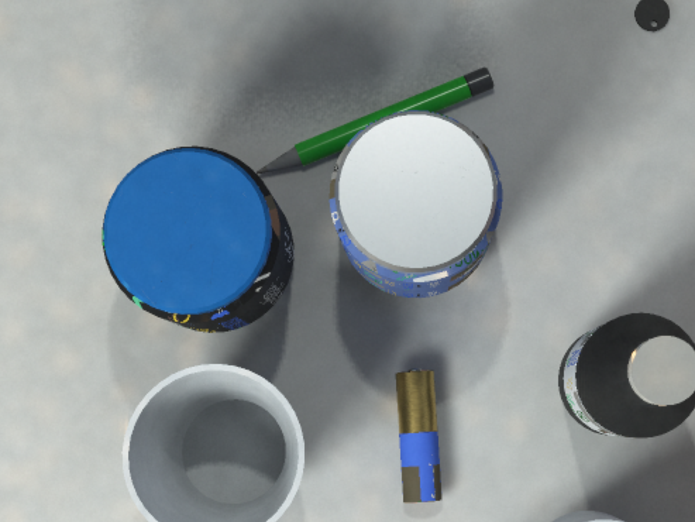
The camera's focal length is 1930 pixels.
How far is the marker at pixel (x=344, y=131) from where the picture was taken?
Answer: 106 cm
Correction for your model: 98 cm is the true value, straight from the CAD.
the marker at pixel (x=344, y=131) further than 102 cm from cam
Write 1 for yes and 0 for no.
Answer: 0
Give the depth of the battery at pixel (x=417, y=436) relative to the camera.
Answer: 96 cm
